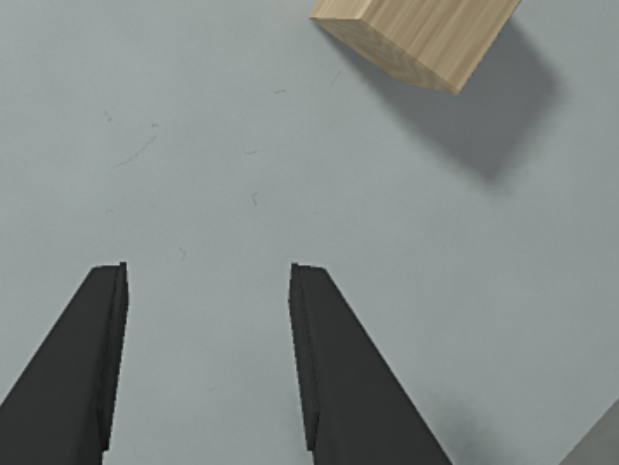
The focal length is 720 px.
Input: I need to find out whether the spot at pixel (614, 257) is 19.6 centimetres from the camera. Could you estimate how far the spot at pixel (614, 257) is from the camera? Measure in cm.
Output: 24.7
